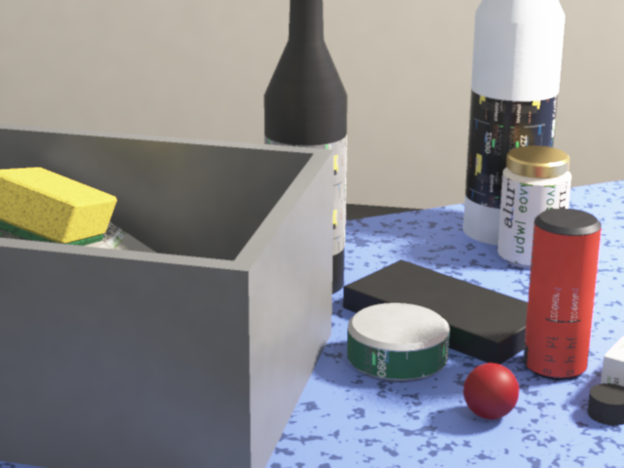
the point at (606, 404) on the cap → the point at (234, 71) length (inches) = 108.8
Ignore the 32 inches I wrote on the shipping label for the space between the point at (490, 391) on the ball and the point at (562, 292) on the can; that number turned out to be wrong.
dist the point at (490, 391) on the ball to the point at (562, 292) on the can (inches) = 4.3
